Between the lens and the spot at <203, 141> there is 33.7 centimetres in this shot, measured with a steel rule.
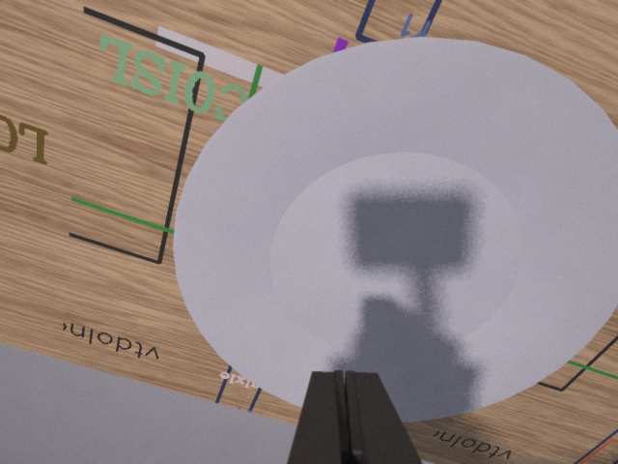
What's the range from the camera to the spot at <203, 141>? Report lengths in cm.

33.7 centimetres.

